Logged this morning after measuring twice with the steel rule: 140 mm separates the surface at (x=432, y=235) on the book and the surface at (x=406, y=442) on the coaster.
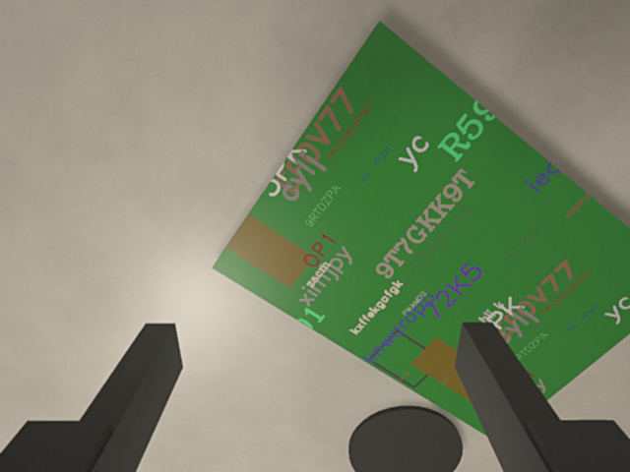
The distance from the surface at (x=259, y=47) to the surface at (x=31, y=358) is 220 mm.
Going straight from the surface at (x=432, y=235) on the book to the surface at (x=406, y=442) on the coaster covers 140 mm.
